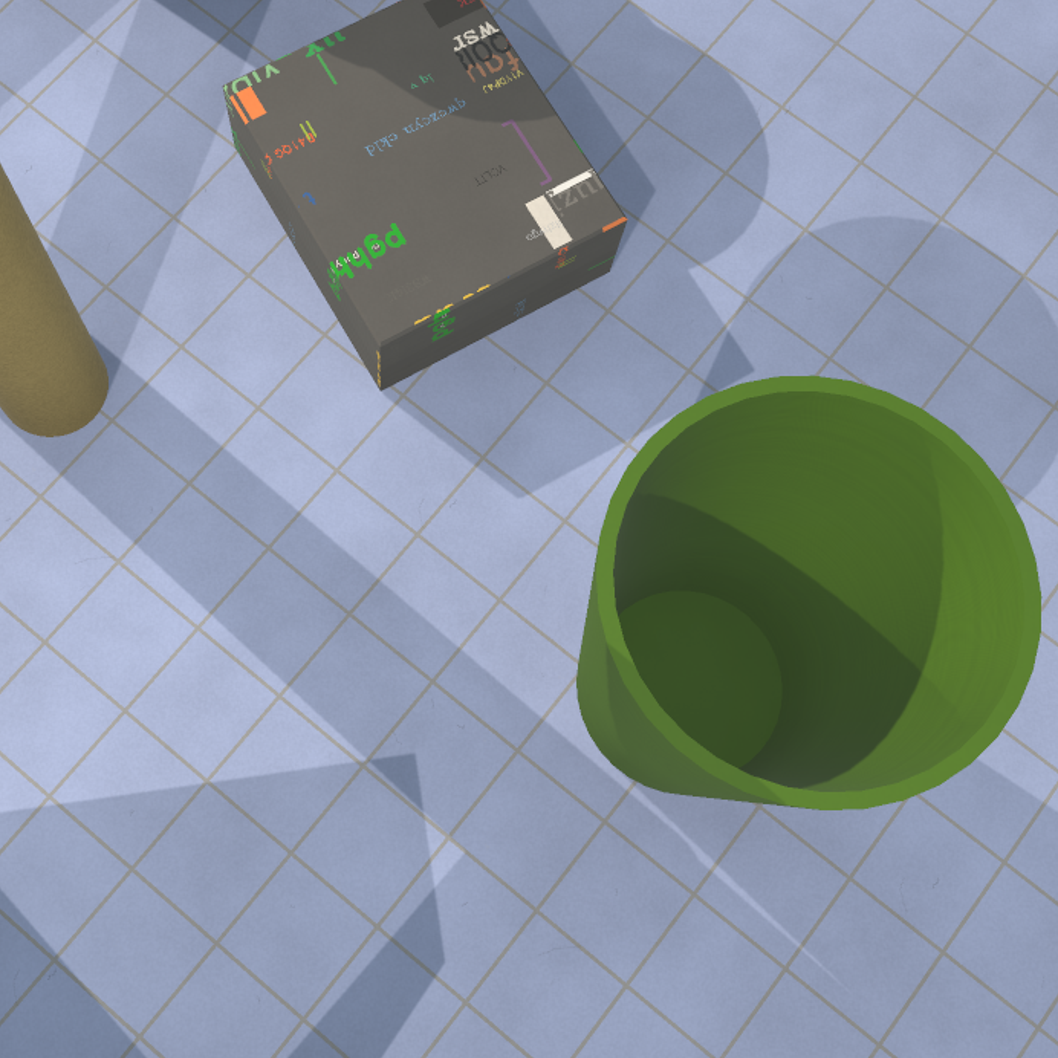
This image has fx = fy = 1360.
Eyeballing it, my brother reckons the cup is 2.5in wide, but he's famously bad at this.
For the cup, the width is 3in.
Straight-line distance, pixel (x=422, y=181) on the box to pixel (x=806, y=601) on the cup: 5.6in.
